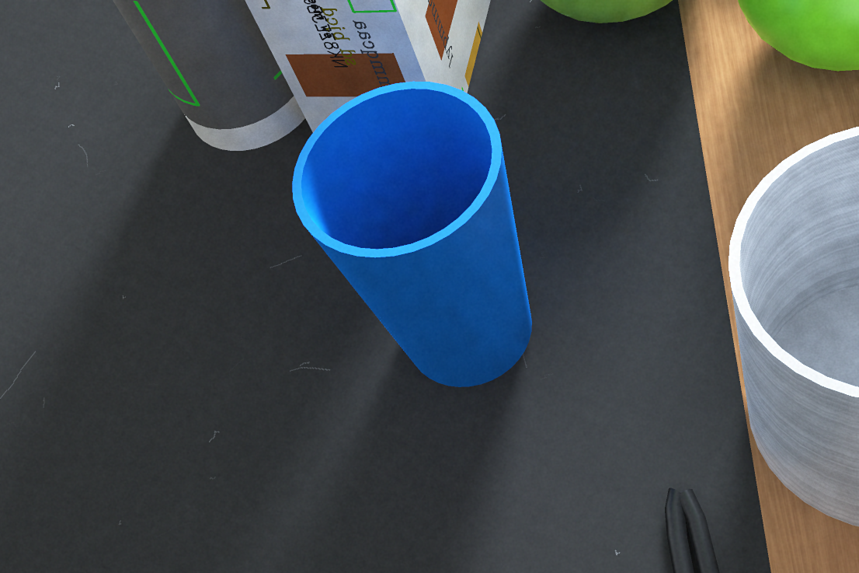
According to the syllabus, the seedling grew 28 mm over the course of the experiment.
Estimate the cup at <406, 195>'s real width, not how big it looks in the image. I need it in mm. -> 62
